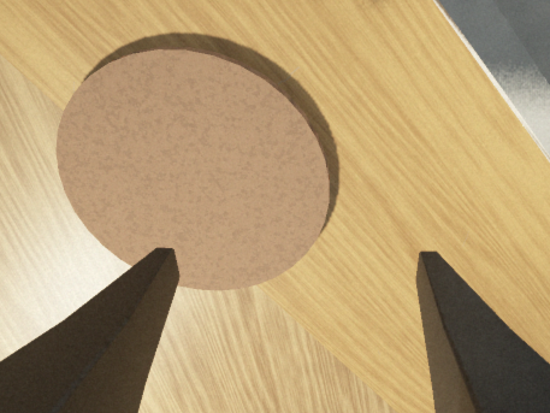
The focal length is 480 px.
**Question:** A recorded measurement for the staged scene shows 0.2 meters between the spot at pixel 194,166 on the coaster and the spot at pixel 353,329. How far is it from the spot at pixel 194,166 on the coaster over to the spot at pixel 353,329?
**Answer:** 0.2 meters

